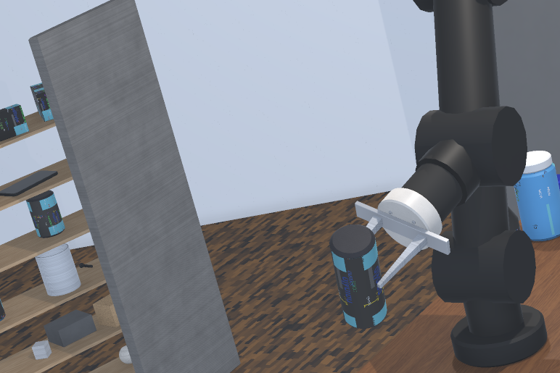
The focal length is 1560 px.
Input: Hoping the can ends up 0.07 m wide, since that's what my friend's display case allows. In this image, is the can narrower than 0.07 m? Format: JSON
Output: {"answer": true}
